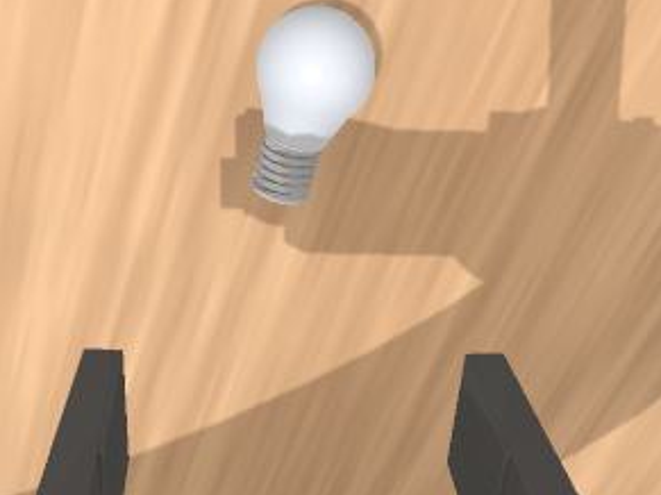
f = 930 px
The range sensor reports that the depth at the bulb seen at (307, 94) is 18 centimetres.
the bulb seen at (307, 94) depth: 18 centimetres
